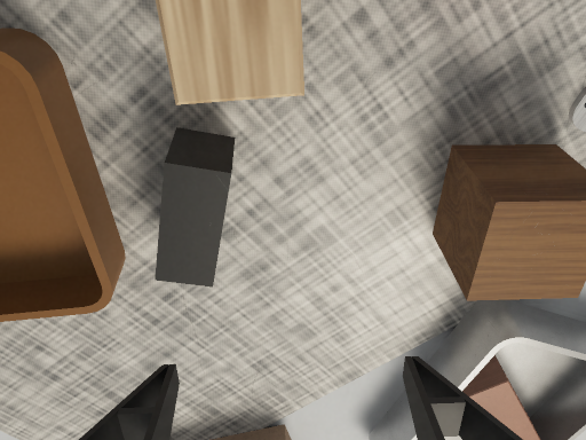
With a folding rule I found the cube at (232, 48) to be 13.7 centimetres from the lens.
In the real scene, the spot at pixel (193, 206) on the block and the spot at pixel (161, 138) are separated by 3.6 centimetres, point to point.
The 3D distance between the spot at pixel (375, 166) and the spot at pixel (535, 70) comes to 7 centimetres.
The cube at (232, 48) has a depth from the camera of 13.7 centimetres.
